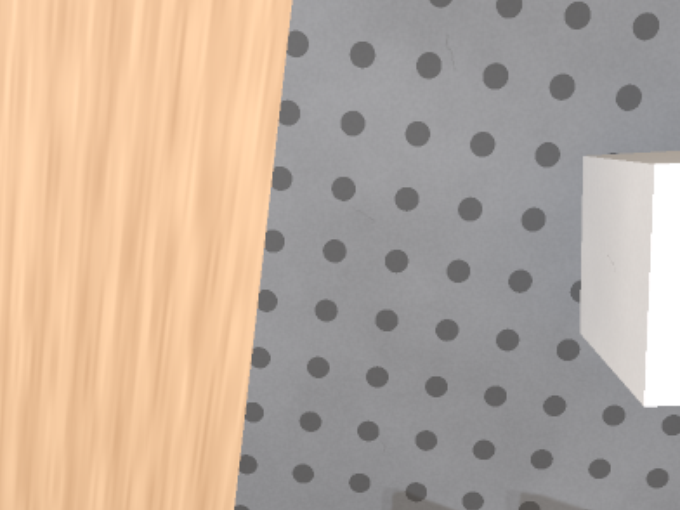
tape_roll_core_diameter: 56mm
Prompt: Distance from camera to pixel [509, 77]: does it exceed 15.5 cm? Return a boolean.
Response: false

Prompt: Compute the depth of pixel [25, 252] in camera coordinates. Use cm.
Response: I'd say 14.8 cm.

